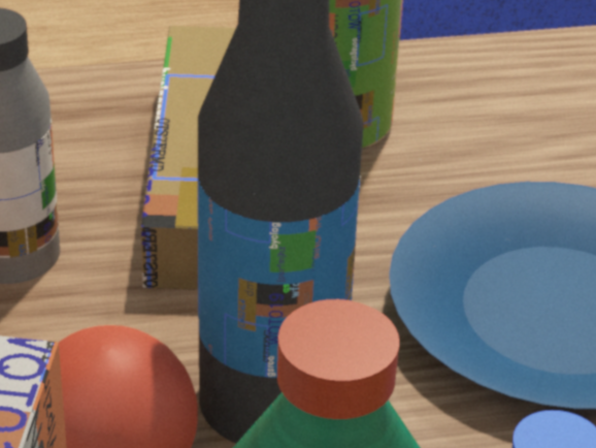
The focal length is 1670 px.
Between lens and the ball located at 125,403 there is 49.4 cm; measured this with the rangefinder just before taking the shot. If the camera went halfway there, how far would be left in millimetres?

247 mm

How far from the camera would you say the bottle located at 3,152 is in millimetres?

574 mm

